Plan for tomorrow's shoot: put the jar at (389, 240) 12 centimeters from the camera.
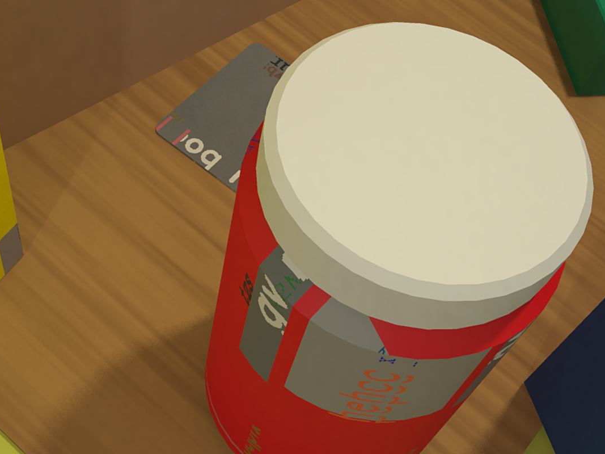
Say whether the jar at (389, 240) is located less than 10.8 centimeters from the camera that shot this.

no

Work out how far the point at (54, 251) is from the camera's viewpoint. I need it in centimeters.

27.4

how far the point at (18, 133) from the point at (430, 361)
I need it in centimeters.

17.2

